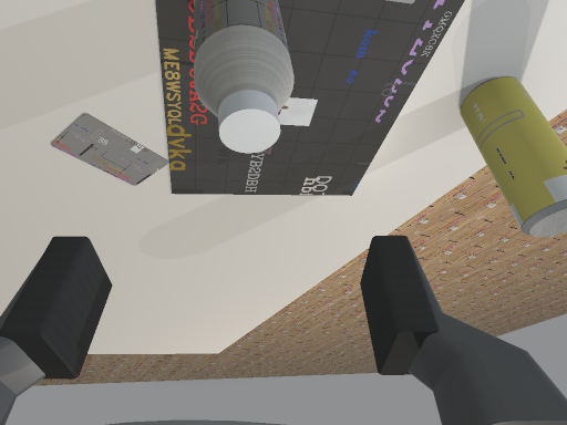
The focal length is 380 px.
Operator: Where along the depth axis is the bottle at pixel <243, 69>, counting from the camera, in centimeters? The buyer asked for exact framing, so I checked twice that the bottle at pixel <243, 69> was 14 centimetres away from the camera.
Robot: 14 centimetres
